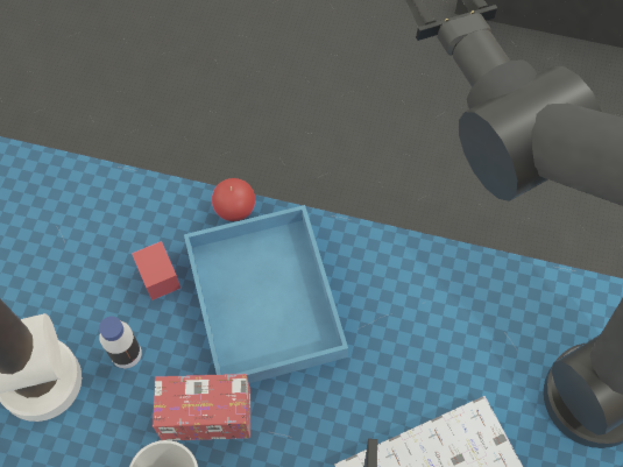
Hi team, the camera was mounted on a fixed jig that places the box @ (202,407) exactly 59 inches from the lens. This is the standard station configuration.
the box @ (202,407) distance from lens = 59 inches.
